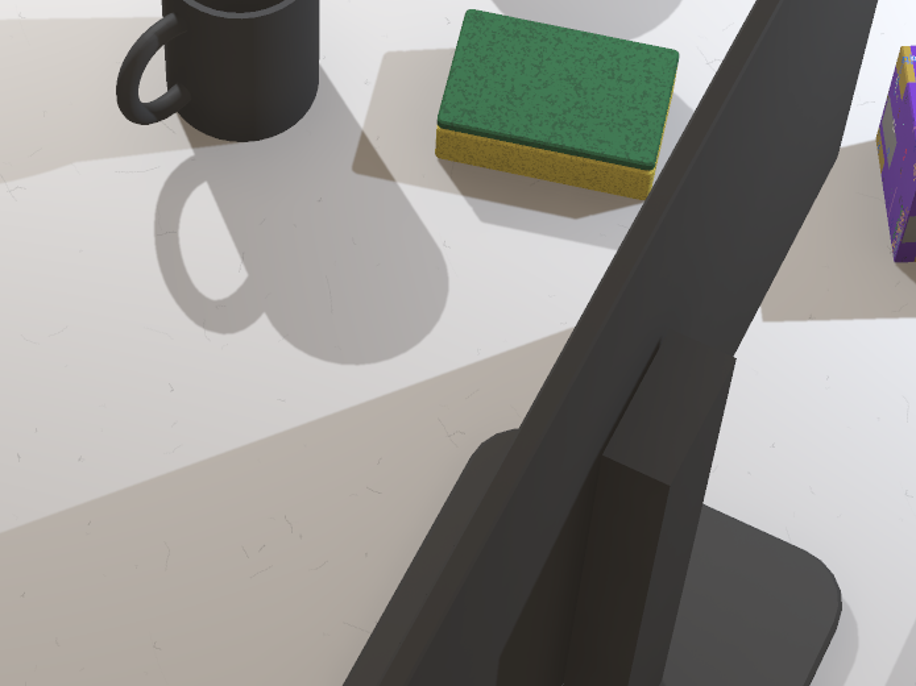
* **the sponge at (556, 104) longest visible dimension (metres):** 0.1
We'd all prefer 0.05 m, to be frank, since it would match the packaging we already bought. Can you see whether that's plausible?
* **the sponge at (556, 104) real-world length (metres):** 0.1
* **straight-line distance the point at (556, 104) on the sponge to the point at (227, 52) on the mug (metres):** 0.15
